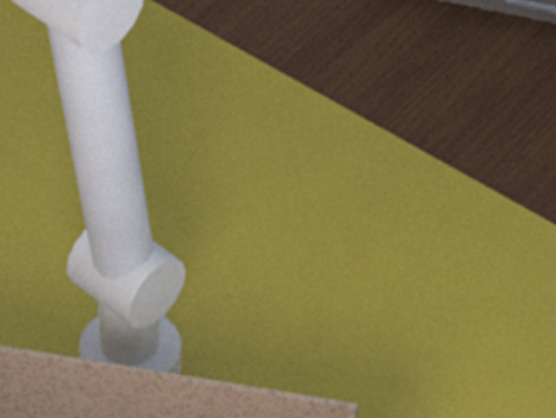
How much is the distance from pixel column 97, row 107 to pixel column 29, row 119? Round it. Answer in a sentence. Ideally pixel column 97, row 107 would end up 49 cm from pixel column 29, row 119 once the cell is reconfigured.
The distance is about 54 cm.
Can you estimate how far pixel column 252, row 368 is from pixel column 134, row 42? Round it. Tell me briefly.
Around 45 cm, point to point.
